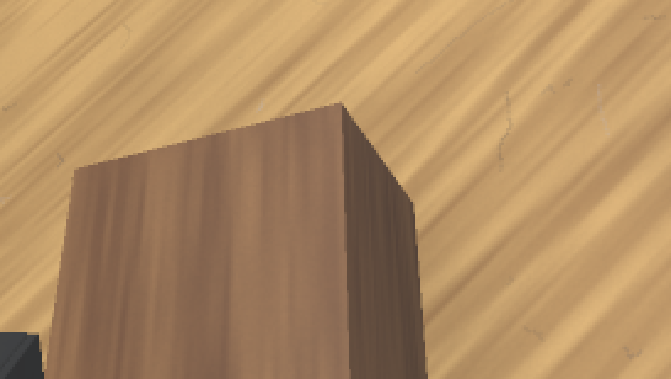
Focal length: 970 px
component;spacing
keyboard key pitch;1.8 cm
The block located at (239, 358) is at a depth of 14.5 cm.
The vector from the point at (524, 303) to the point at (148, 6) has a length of 12.8 cm.
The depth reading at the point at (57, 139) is 23.7 cm.
